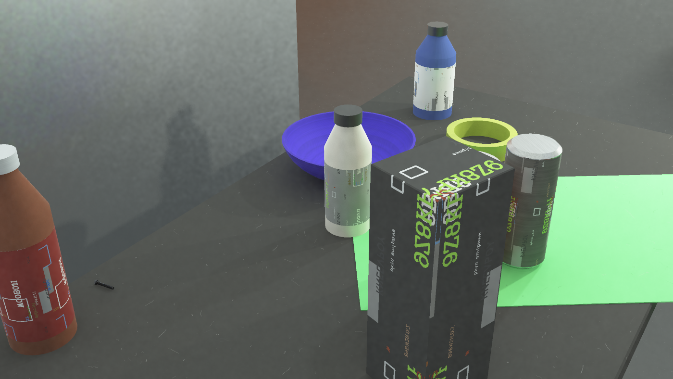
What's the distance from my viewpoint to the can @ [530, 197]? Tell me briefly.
That's 71.2 cm.
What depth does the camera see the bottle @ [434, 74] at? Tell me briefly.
Estimated at 105.5 cm.
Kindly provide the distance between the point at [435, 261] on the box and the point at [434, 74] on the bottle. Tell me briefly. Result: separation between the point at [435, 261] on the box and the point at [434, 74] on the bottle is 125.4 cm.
No need to estimate: it's 125.4 cm.
